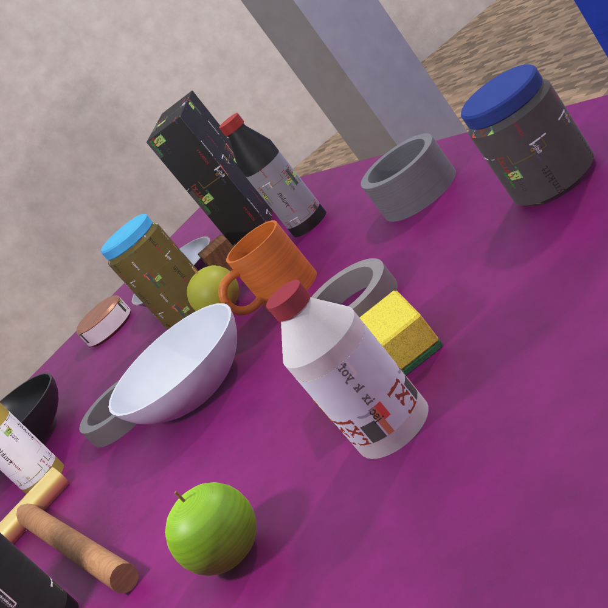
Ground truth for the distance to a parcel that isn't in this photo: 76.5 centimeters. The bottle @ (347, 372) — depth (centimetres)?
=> 65.7
